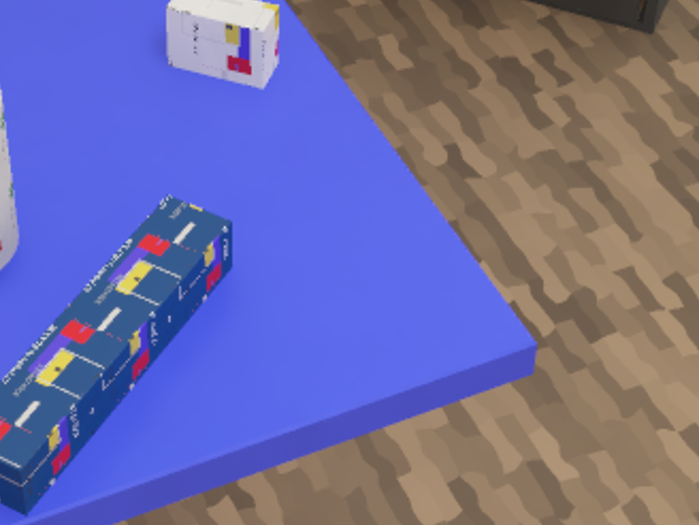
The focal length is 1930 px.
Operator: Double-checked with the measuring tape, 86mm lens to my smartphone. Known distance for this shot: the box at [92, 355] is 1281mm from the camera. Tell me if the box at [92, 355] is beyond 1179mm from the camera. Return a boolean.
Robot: True
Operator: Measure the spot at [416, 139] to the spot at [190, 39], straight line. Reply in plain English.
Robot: It comes to 1614mm.
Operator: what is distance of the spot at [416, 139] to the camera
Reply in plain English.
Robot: Depth: 3133mm.
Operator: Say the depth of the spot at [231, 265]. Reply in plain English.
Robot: 1404mm from the camera.
